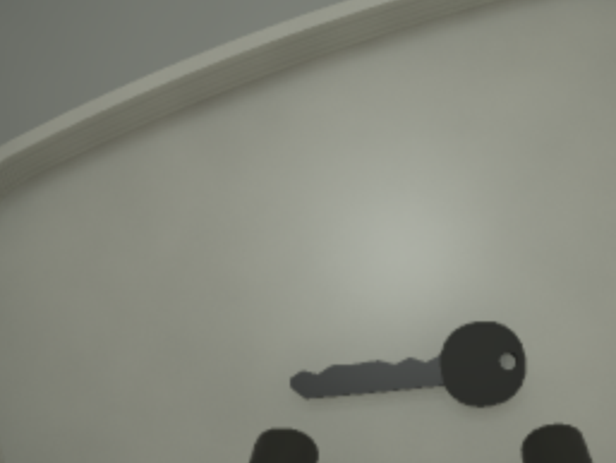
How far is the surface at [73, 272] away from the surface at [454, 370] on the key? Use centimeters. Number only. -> 10.1
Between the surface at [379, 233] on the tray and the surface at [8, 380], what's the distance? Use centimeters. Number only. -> 10.7
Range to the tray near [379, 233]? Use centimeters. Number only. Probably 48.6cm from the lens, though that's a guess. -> 14.9
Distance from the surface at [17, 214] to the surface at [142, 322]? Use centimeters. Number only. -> 5.3
